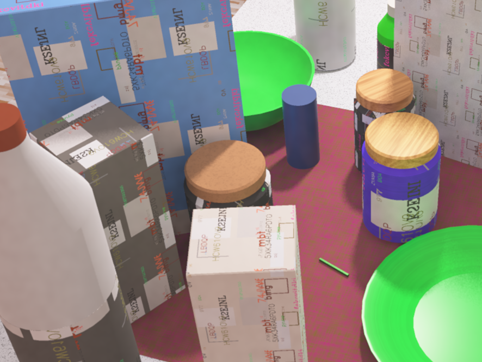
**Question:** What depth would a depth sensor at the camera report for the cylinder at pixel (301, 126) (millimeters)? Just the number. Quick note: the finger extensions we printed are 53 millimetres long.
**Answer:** 970

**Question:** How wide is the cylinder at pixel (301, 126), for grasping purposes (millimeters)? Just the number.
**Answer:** 35

